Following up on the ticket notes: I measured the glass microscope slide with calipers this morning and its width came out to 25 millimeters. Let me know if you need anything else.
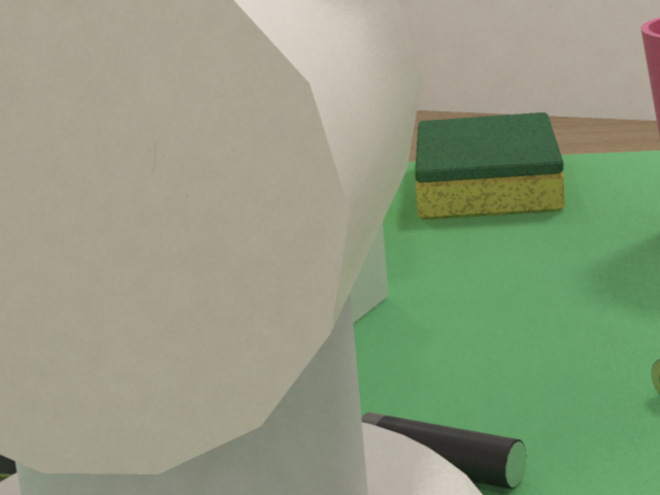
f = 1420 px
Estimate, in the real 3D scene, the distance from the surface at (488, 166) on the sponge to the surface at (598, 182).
Just about 75 millimeters.

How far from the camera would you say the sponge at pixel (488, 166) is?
Estimated at 651 millimeters.

